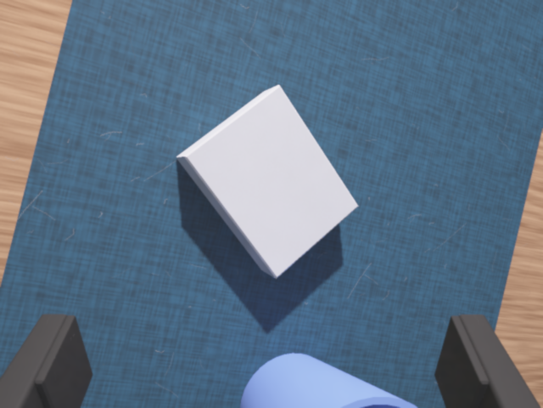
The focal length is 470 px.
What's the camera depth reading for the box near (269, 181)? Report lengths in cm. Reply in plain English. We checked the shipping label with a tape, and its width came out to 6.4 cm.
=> The scene depth at the box near (269, 181) is 21.3 cm.
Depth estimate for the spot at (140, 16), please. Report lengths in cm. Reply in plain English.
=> The scene depth at the spot at (140, 16) is 20.9 cm.
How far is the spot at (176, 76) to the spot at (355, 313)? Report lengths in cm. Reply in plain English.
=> A string stretched from the spot at (176, 76) to the spot at (355, 313) would measure 15.5 cm.
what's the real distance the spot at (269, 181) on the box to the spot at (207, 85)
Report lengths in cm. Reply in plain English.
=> From the spot at (269, 181) on the box to the spot at (207, 85) it is 5.5 cm.
